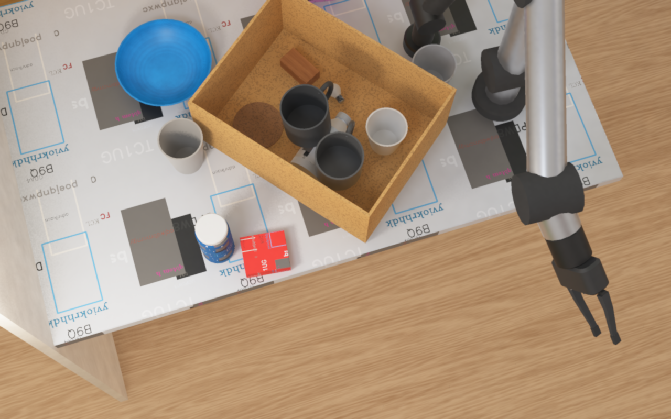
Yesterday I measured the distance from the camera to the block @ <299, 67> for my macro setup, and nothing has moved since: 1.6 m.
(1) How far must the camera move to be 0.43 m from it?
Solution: It works out to 1.17 m.
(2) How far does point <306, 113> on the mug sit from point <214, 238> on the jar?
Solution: As the crow flies, point <214, 238> on the jar to point <306, 113> on the mug is 0.26 m.
